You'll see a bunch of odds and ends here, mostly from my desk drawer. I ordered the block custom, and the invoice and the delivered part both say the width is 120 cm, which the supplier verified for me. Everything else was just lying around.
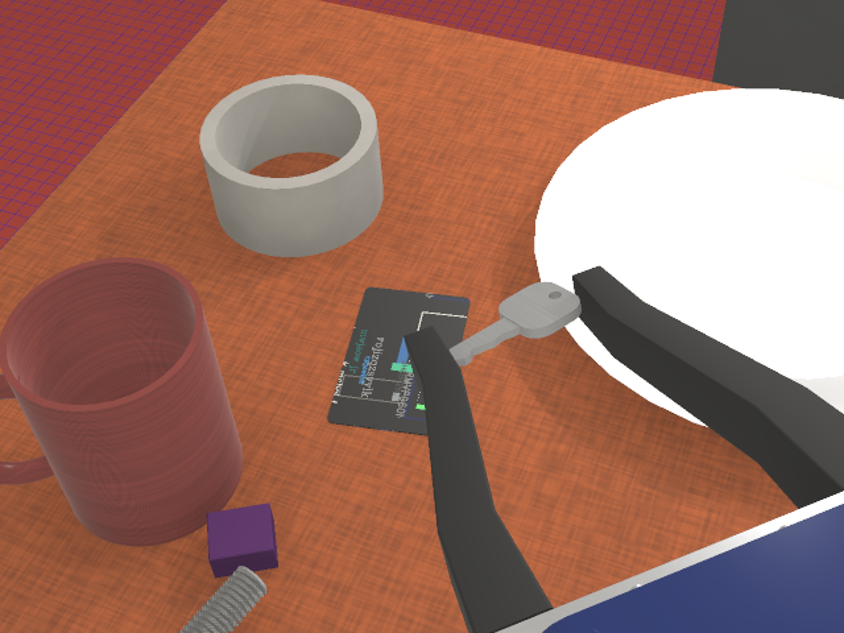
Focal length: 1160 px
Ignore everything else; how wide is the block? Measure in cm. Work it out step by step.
120 cm can't be right, so I'll go by the picture.
Depth ≈ 47.7 cm
Edge pixels: (209, 546), (275, 534)
Size in the image = sqrt((275 - 209)^2 + (546 - 534)^2) = 67 px
Actual size = depth * size in the image / focal length = 47.7 * 67 / 1160 = 2.8 cm
